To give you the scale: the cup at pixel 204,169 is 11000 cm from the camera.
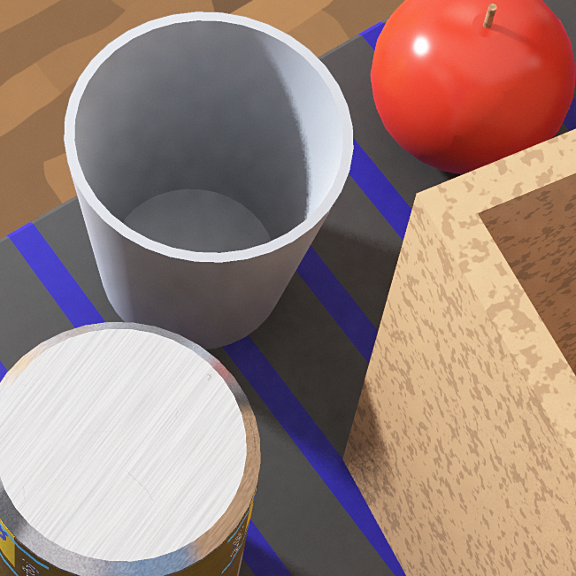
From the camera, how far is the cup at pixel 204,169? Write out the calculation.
11000 cm can't be right, so I'll go by the picture.
Real span ≈ 8.2 cm
Opposite edges: (70, 100), (313, 239)
Span in pixels = √((313 − 70)² + (239 − 100)²) = 280 px
Focal length ≈ 2530 px
Depth = focal length × real span / span in pixels = 2530 × 8.2 / 280 = 74.1 cm
